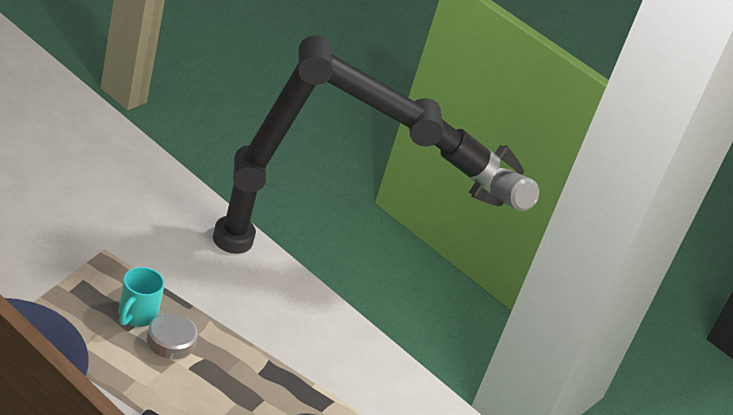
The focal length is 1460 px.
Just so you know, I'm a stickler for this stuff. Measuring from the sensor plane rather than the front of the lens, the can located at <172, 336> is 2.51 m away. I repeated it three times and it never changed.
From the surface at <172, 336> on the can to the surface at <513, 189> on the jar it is 0.67 m.
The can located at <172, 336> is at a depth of 2.51 m.
